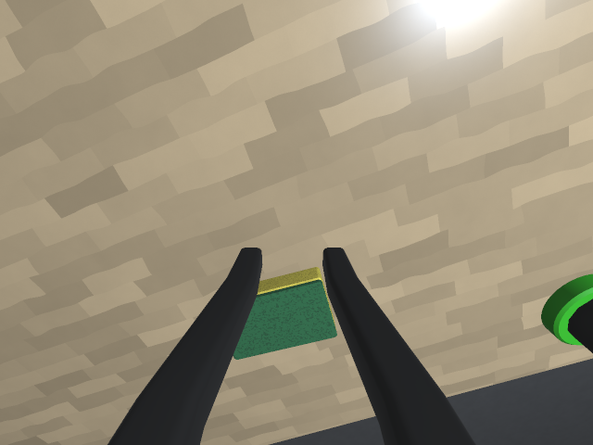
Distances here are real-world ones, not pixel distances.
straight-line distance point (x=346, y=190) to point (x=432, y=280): 0.145 m
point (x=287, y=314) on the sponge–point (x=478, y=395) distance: 2.109 m
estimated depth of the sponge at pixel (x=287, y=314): 0.283 m
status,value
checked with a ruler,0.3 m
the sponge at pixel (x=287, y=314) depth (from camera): 0.3 m
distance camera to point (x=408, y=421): 0.061 m
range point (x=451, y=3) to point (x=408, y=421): 0.277 m
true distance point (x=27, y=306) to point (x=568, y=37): 0.583 m
